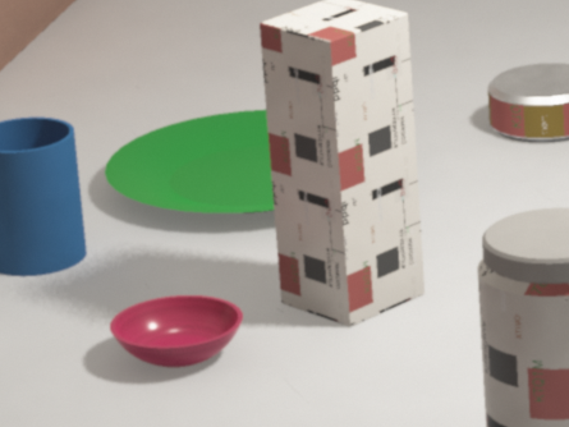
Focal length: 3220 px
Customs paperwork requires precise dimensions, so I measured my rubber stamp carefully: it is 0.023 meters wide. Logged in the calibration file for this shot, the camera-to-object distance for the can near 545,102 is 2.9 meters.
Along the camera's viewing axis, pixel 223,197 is 2.8 meters out.
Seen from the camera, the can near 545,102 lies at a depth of 2.9 meters.
